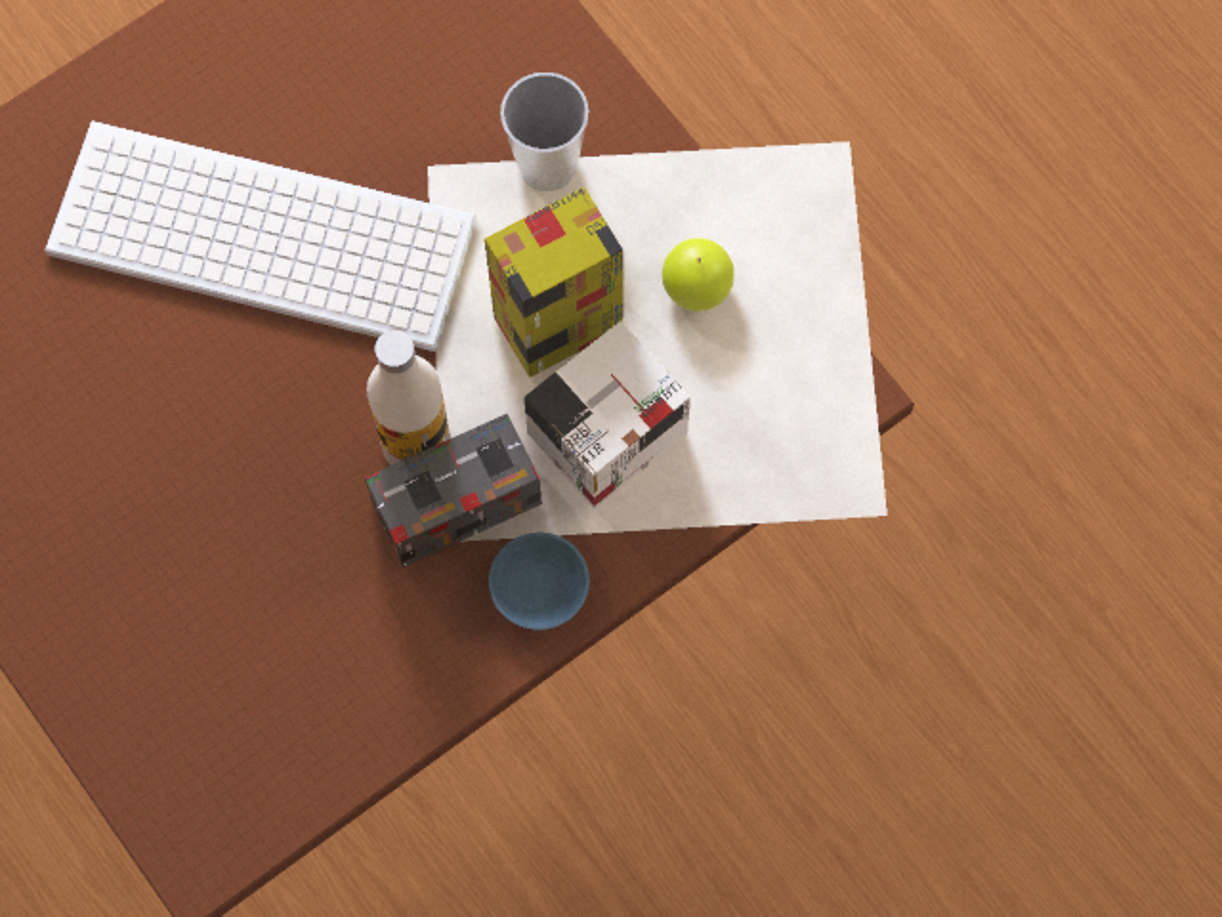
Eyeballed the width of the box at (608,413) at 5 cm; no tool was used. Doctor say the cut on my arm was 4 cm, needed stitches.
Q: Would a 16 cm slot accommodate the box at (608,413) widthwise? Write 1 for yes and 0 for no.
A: 1
